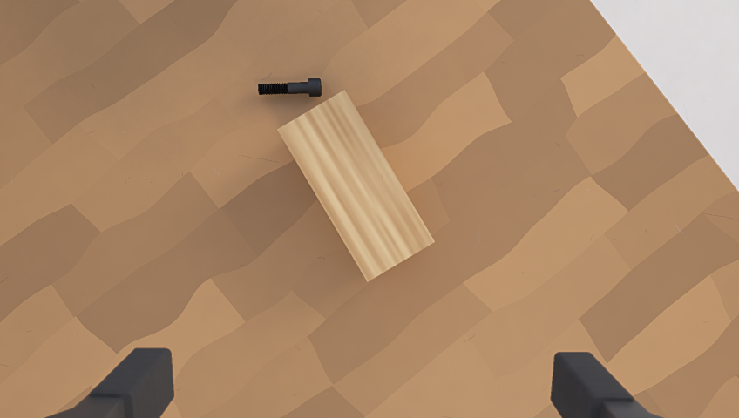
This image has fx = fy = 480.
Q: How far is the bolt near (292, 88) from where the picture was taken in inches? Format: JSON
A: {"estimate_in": 9.6}
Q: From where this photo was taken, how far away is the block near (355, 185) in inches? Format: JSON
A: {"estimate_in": 8.8}
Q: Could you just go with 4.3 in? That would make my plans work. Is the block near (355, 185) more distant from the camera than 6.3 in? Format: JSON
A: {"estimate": true}
